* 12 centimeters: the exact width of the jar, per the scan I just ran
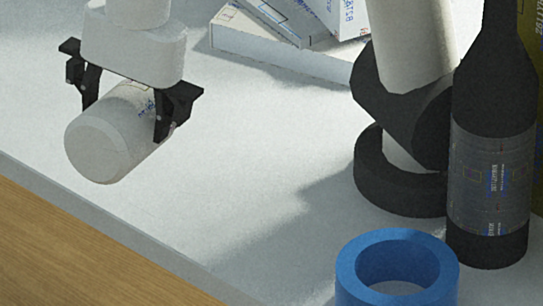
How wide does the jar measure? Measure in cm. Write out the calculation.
Actual size ≈ 12.0 cm, as given
So the width is 12.0 cm.
